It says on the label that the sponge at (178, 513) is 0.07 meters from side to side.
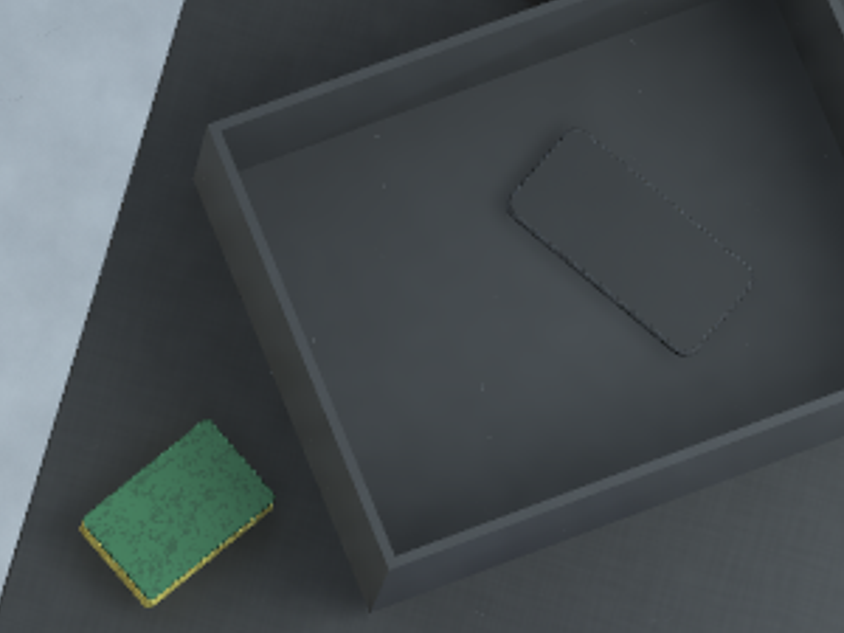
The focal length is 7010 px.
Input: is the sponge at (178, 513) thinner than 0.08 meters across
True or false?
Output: true
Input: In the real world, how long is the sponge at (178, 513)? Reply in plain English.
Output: It's 0.11 meters long.
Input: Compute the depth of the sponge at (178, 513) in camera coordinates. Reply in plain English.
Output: 4.45 meters.
